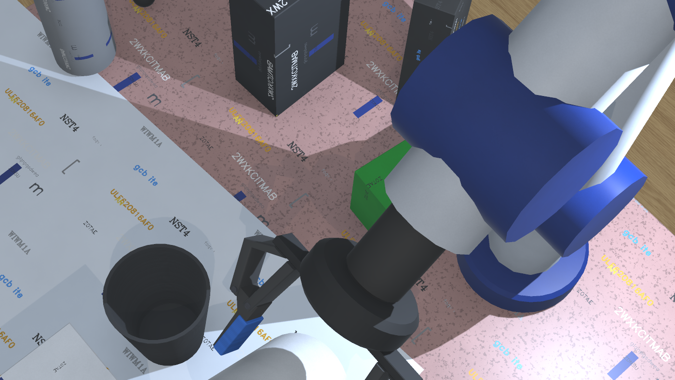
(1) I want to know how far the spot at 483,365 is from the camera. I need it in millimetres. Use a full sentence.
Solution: The spot at 483,365 sits 860 millimeters from the camera.
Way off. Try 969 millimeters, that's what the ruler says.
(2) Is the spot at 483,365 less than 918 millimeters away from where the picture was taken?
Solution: no
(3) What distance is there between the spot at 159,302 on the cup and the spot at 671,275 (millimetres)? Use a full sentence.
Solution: The 3D distance between the spot at 159,302 on the cup and the spot at 671,275 comes to 538 millimeters.
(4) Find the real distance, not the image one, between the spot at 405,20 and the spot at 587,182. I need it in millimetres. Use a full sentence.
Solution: In the real scene, the spot at 405,20 and the spot at 587,182 are separated by 435 millimeters, point to point.
